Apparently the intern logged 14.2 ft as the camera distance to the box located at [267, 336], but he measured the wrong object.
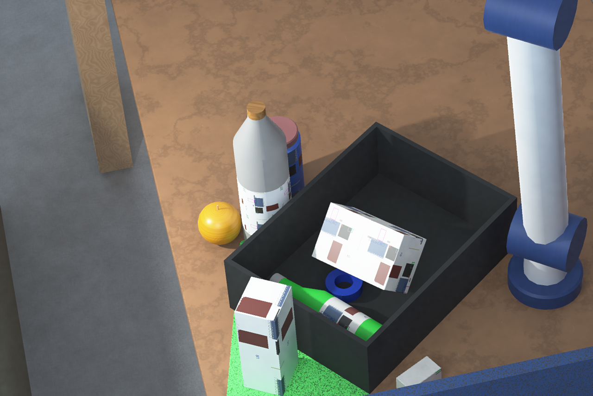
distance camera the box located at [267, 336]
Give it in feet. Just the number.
10.3
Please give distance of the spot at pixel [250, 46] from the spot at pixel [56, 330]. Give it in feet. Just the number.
3.1
